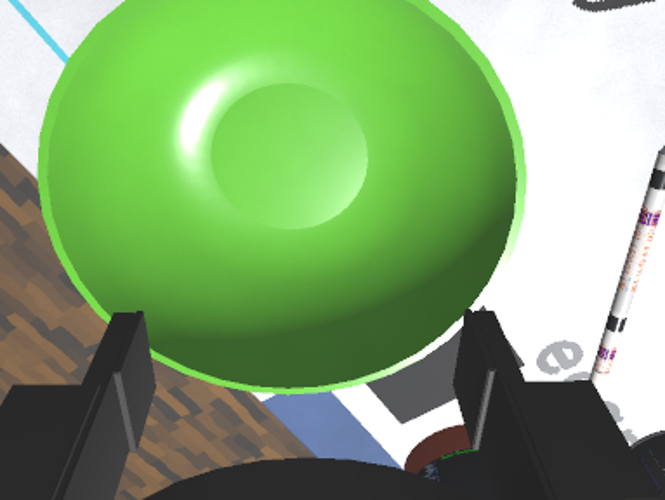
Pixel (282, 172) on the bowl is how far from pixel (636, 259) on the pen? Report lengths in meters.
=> roughly 0.15m
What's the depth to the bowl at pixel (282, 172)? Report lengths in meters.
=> roughly 0.224m
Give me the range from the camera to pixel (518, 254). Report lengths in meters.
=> roughly 0.25m
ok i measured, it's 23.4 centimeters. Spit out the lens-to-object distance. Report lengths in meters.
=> 0.234m
